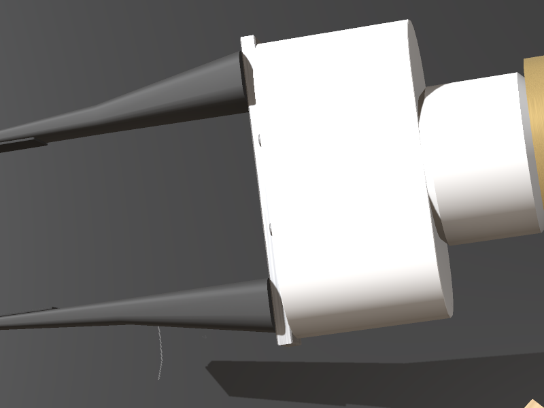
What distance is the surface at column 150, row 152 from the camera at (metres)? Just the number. 0.88
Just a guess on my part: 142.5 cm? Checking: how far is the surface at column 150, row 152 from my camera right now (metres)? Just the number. 0.88
